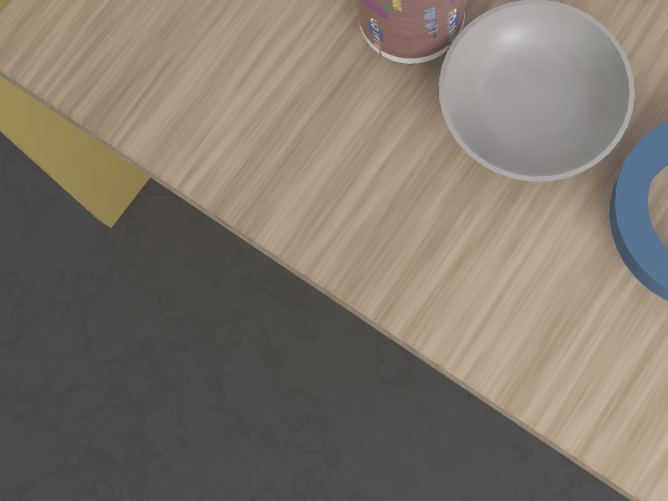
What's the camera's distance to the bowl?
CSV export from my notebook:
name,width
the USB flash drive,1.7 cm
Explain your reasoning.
Real size ≈ 11.4 cm
Opposite edges: (439, 90), (634, 90)
Size in pixels = 634 - 439 = 195 px
Focal length ≈ 1150 px
Depth = focal length * real size / size in pixels = 1150 * 11.4 / 195 = 67.2 cm
